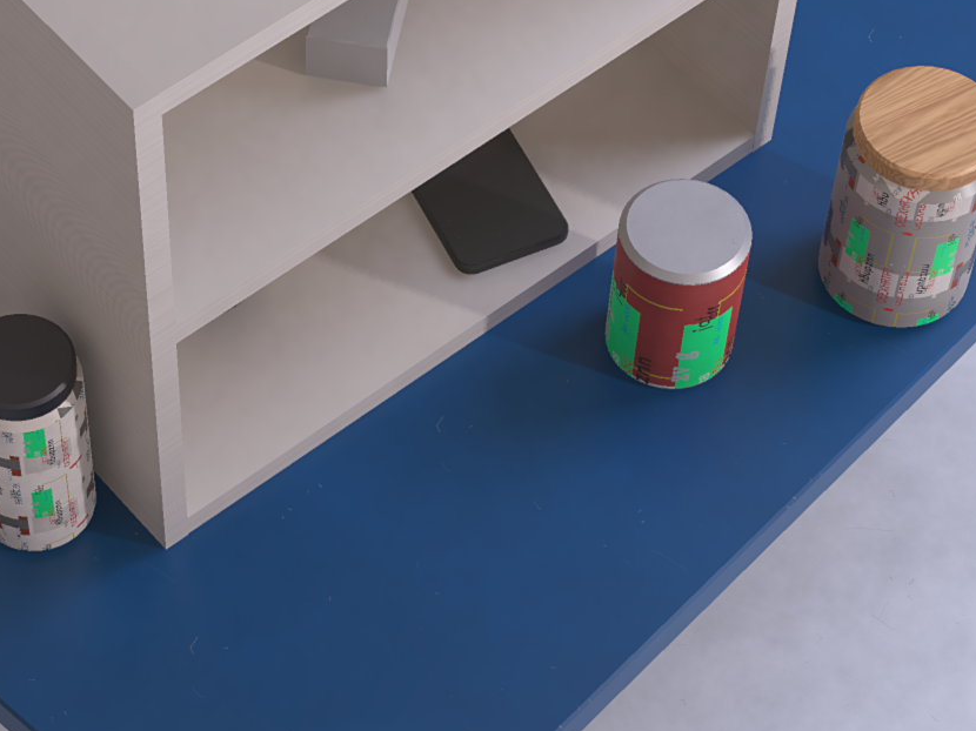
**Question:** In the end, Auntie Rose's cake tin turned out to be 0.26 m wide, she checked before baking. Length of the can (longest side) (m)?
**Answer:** Roughly 0.13 m

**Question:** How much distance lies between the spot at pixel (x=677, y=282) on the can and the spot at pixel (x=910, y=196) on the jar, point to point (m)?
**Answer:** Roughly 0.14 m

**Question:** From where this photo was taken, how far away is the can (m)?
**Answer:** Roughly 1.75 m

